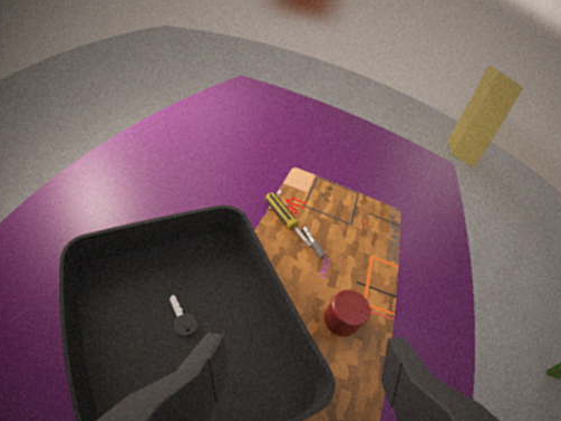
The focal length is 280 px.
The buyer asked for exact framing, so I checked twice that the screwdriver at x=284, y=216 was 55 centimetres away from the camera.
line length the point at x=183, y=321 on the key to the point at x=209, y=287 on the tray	7 centimetres.
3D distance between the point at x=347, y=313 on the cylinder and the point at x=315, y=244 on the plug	16 centimetres.
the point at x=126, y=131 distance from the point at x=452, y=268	93 centimetres.
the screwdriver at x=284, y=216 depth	55 centimetres.
